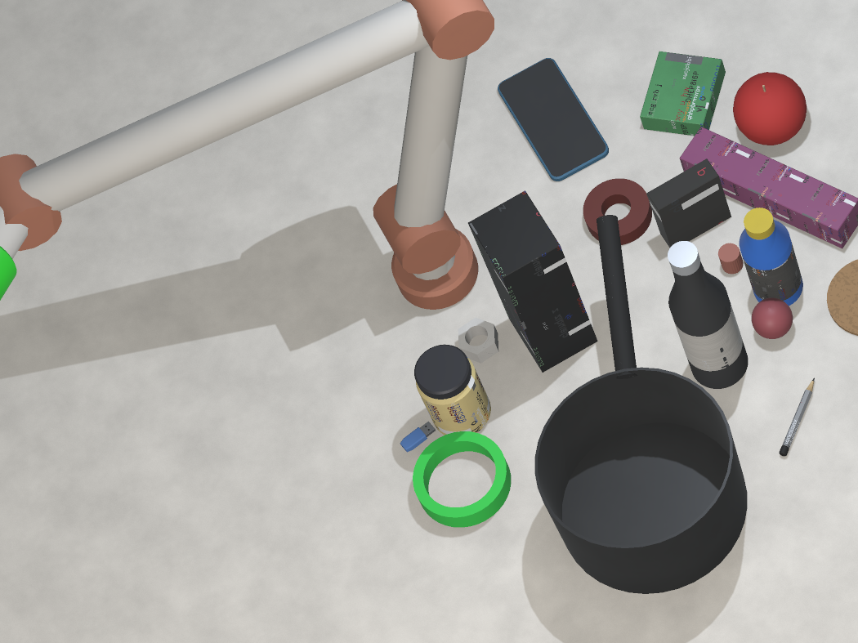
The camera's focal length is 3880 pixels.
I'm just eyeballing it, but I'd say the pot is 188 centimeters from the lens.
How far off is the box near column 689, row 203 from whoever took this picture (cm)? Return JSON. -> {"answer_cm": 403}
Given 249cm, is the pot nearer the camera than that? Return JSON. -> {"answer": false}
